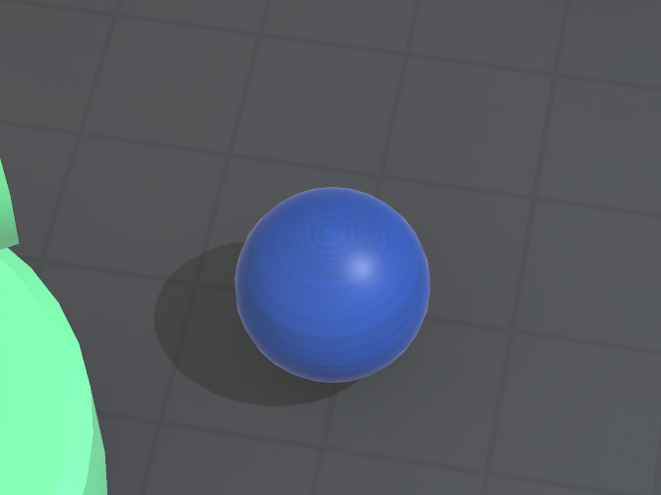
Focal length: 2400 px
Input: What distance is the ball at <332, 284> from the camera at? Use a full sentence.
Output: In camera coordinates, the ball at <332, 284> has a depth of 18.5 inches.
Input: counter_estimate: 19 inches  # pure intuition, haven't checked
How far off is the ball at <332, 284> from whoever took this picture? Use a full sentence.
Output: The z-distance from the camera to the ball at <332, 284> is 18.5 inches.
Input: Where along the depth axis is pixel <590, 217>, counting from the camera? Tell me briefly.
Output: The range from the camera to pixel <590, 217> is 20.5 inches.
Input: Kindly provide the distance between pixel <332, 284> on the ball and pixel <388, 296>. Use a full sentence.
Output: The direct distance between pixel <332, 284> on the ball and pixel <388, 296> works out to 0.5 inches.
